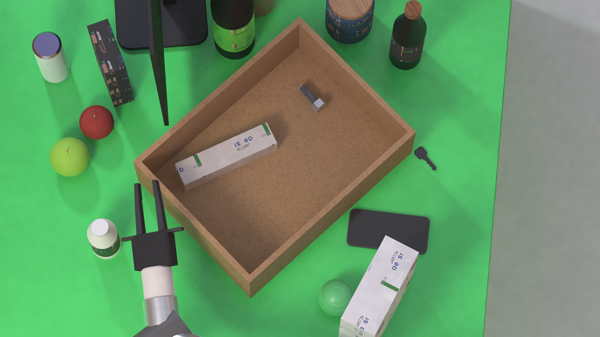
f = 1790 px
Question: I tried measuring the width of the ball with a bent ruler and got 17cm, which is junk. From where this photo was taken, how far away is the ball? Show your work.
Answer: Actual span: about 5.7 cm
Opposite edges: (320, 288), (348, 303)
Span in pixels = sqrt((348 - 320)^2 + (303 - 288)^2) = 32 px
Distance = focal length * actual span / span in pixels = 1790 * 5.7 / 32 = 318.8 cm
